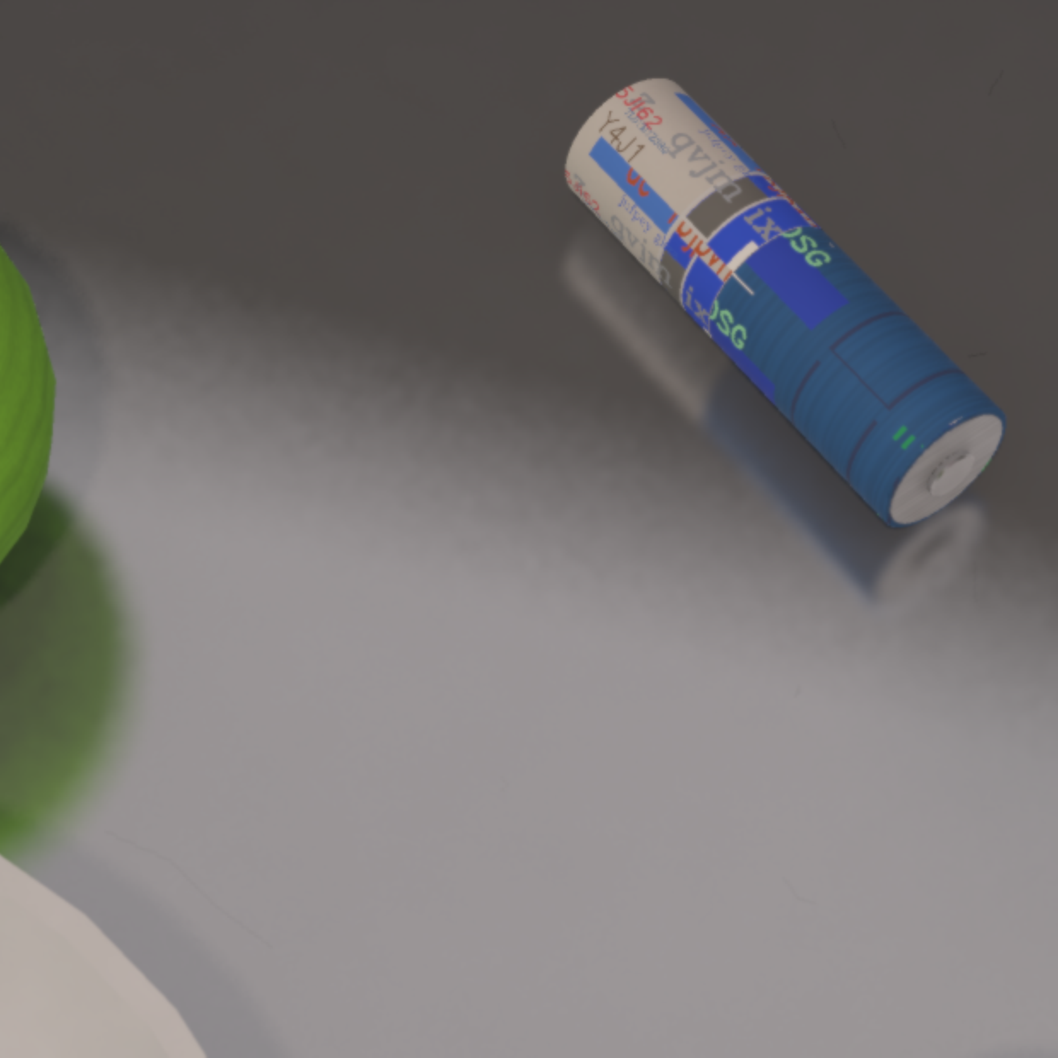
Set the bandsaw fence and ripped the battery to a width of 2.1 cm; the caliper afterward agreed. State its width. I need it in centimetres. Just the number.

2.1

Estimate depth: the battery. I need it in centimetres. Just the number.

33.6

